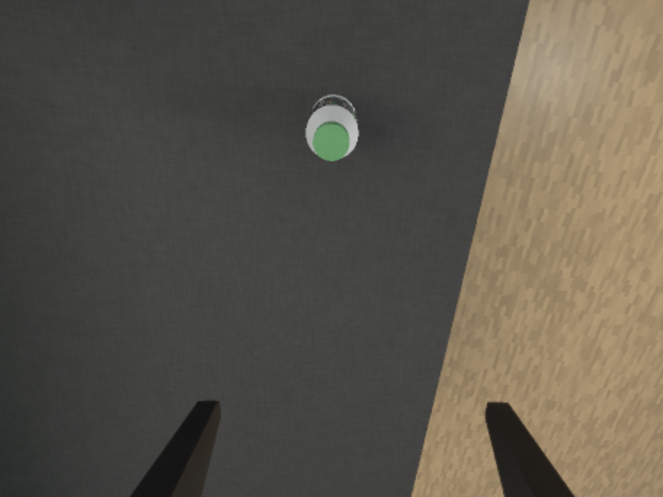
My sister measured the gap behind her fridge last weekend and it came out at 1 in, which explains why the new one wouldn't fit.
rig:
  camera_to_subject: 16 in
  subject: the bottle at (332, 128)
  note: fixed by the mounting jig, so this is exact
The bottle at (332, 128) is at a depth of 16 in.
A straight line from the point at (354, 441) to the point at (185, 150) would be 21 in long.
